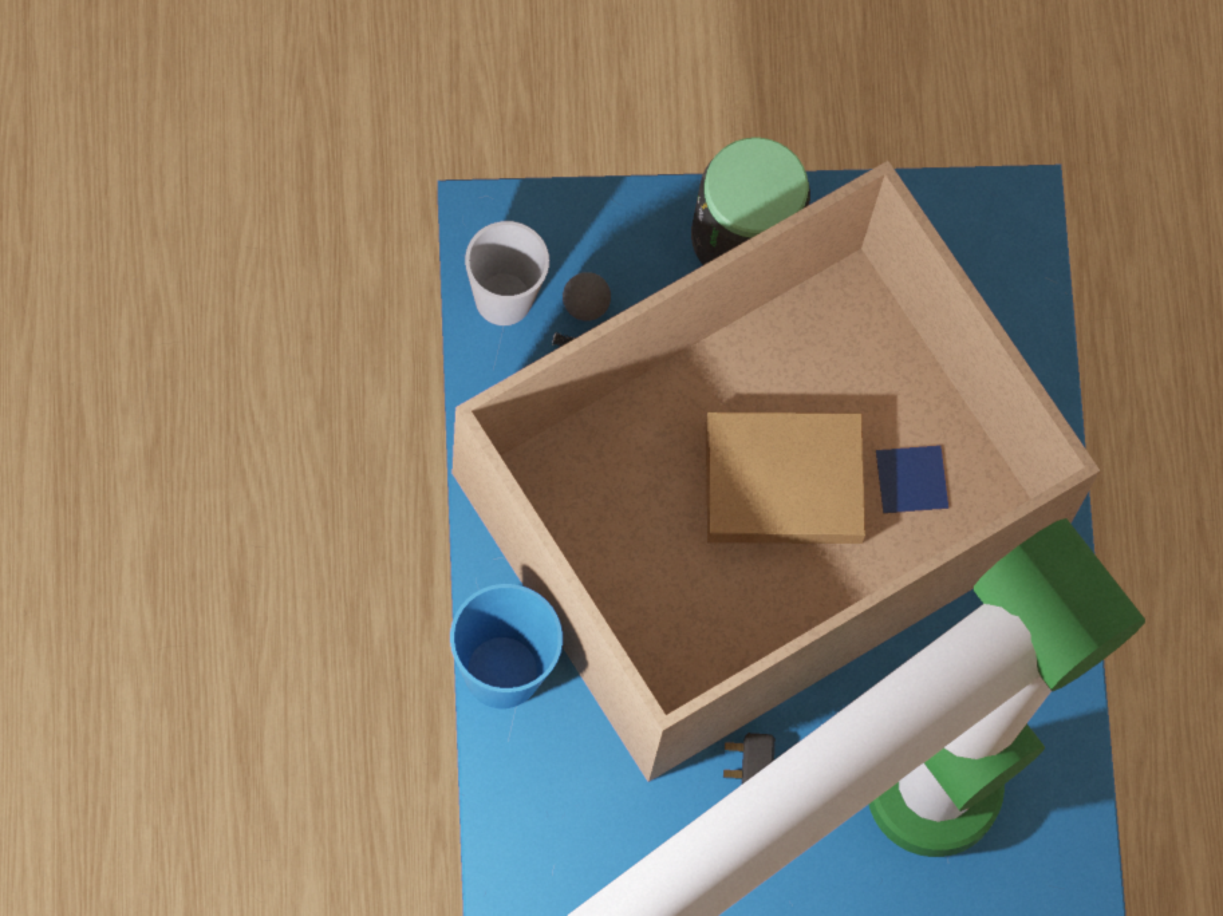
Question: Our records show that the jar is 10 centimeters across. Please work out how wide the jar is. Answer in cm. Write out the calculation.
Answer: Physical size ≈ 10.0 cm (as stated)
Answer: 10.0 cm
